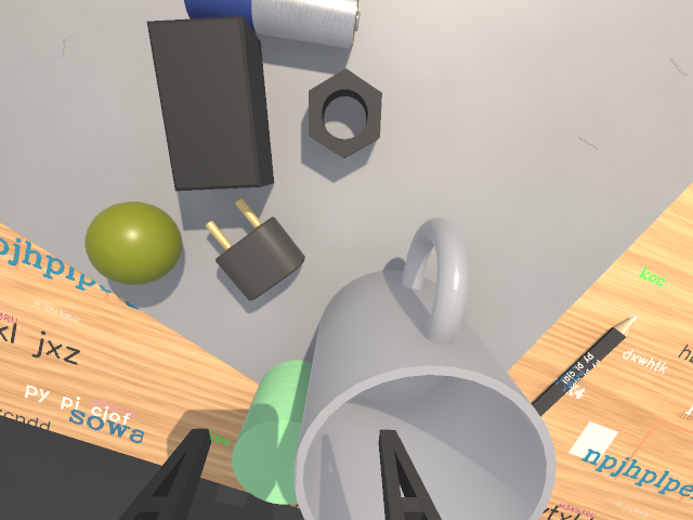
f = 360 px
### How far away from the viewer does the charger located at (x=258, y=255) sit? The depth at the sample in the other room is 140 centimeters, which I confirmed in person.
16.9 centimeters

